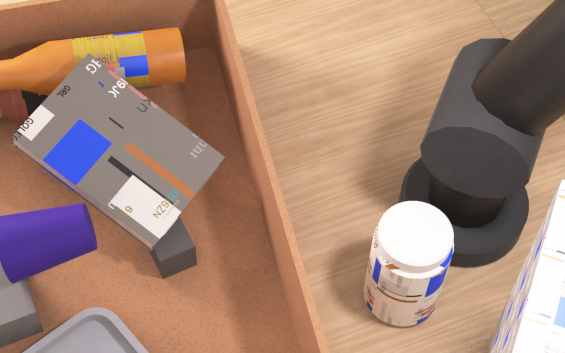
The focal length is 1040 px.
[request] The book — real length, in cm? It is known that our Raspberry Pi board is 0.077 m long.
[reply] Somewhere around 17.7 cm.
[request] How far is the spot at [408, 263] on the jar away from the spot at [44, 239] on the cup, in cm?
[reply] approx 33.6 cm
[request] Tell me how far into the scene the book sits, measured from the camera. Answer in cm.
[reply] Maybe 104 cm.
